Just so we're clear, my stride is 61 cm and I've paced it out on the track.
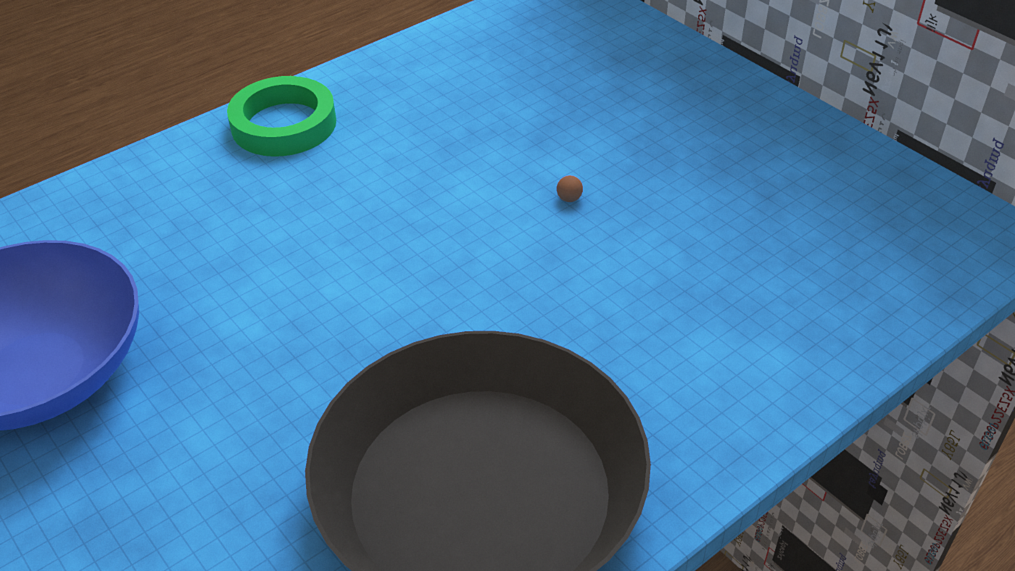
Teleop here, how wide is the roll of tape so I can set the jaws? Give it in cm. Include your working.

Distance from the camera ≈ 108.1 cm
Edges: (230, 124), (334, 107)
Apparent size = √((334 - 230)² + (124 - 107)²) = 105 px
Focal length ≈ 1070 px
Actual size = distance from the camera · apparent size / focal length = 108.1 · 105 / 1070 = 10.6 cm
